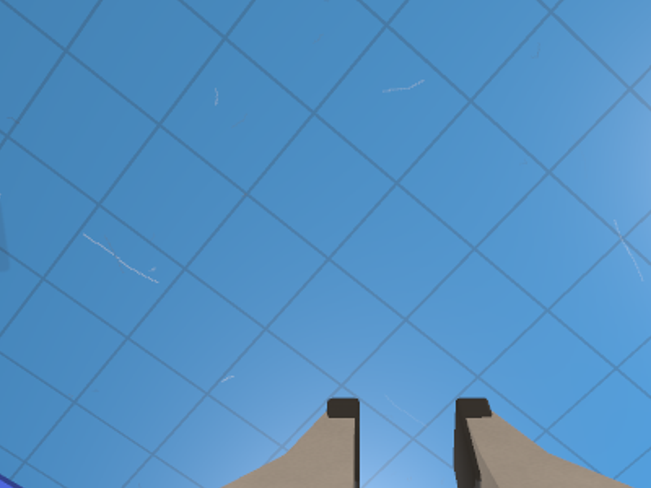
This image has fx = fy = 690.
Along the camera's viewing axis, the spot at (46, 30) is 21 cm out.
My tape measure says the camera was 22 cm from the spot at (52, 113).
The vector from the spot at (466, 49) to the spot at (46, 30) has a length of 12.6 cm.
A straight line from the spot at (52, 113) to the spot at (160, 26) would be 4.4 cm long.
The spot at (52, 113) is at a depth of 22 cm.
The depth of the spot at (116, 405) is 25.5 cm.
